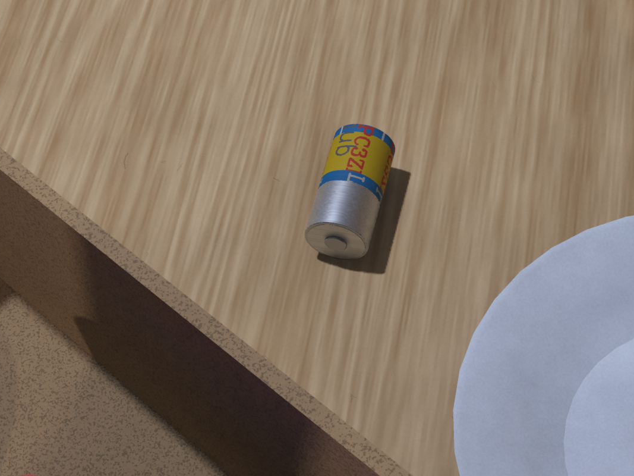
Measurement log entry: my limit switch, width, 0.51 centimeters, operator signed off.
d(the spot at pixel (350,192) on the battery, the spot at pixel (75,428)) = 14 centimeters
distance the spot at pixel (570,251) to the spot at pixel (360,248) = 8 centimeters
